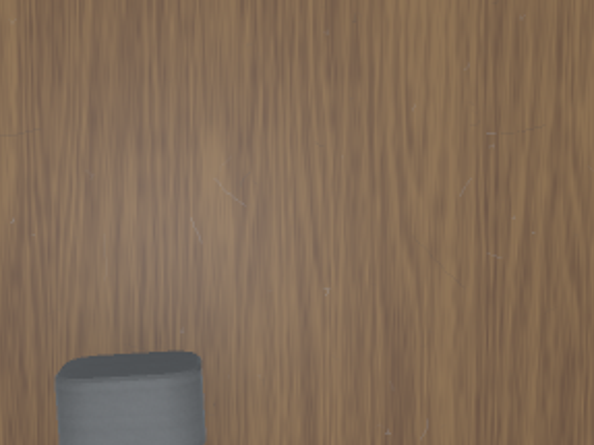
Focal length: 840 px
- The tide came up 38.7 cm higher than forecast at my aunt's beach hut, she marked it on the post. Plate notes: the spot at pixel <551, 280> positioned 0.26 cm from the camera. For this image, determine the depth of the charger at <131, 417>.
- Estimated at 22 cm.
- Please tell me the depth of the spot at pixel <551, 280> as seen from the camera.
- 0.26 cm can't be right. It looks like about 26.7 cm.
